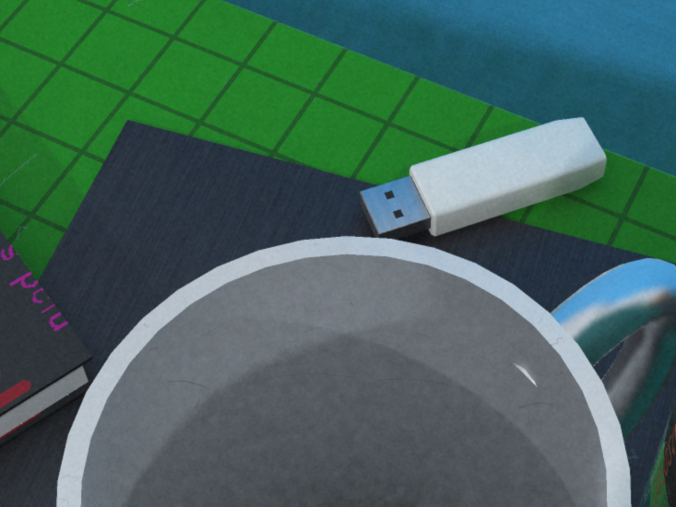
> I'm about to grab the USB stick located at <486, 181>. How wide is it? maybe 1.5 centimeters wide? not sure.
1.6 centimeters
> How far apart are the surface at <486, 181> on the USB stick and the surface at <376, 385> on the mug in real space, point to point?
8.4 centimeters
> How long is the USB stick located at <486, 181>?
5.4 centimeters
